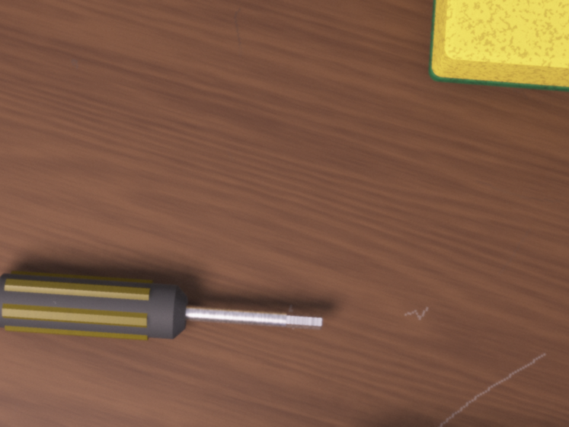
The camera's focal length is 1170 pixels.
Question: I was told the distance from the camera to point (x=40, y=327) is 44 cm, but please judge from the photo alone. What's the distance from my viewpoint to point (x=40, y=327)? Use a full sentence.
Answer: Point (x=40, y=327) has a depth from the camera of 32 cm.

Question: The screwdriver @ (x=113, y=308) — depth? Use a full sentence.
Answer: The z-distance from the camera to the screwdriver @ (x=113, y=308) is 31.7 cm.

